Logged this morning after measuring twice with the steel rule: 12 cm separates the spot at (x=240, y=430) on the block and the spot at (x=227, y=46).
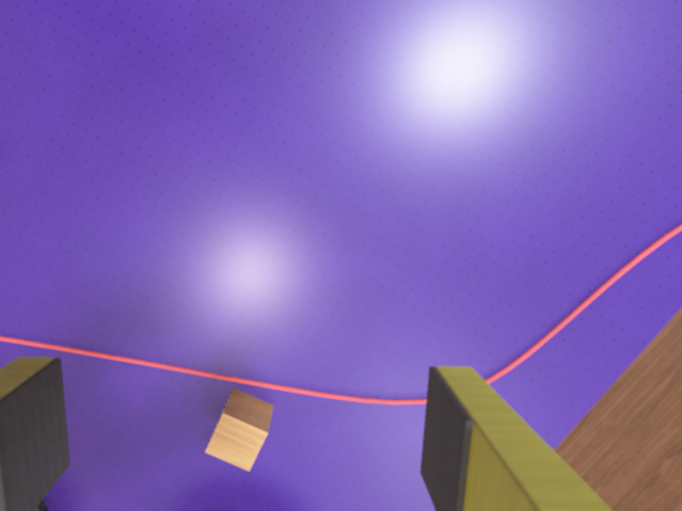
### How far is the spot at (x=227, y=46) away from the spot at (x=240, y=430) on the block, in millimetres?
120 millimetres

